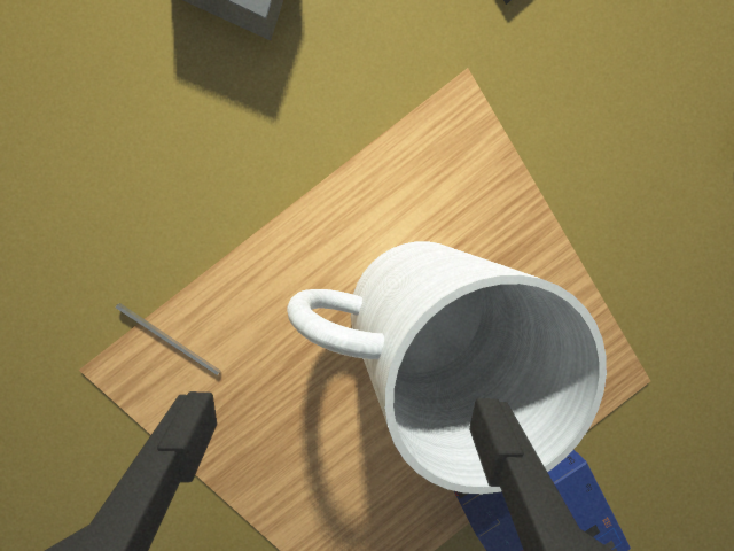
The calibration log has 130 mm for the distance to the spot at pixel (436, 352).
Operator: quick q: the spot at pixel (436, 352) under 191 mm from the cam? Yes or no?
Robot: yes
